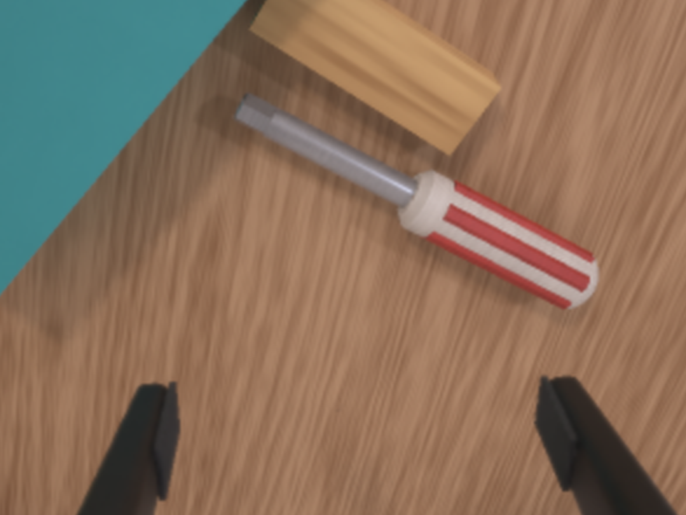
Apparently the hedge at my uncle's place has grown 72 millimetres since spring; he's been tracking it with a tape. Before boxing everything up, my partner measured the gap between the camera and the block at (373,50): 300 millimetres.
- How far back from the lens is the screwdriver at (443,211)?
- 326 millimetres
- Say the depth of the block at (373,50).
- 300 millimetres
